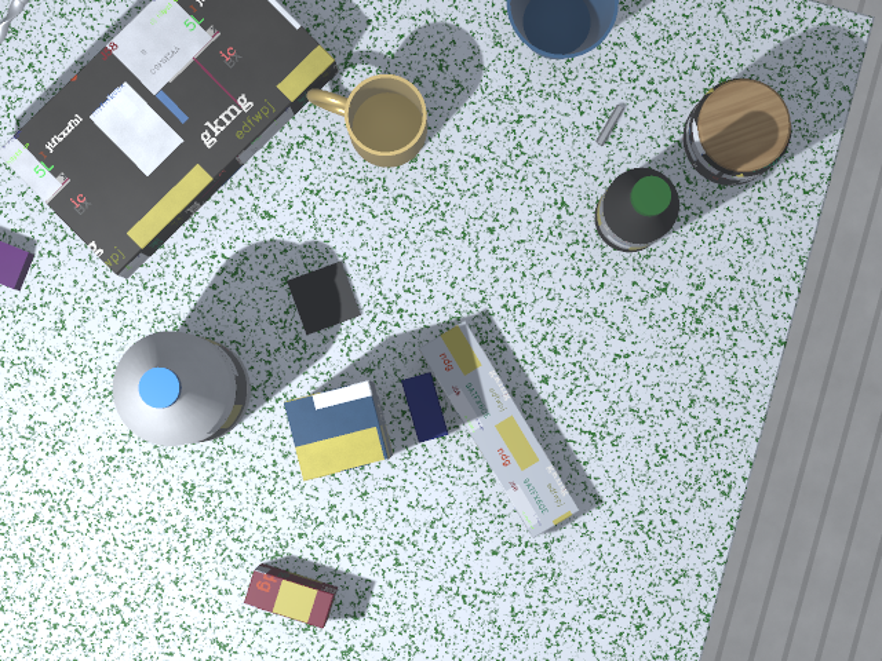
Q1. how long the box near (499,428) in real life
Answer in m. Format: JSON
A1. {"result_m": 0.18}

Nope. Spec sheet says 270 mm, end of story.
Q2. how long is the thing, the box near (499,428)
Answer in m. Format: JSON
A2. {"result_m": 0.27}

